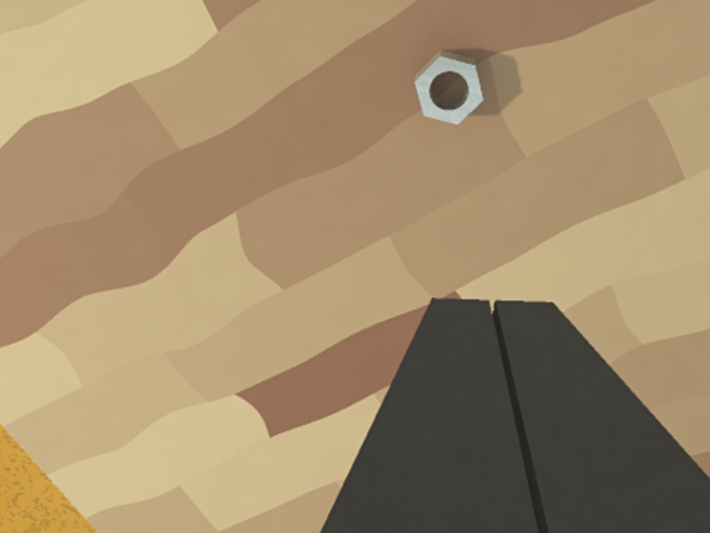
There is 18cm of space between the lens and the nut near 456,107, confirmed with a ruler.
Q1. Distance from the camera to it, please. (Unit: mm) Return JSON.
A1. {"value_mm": 180}

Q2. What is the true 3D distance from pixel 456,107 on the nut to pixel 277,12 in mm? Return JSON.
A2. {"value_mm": 44}

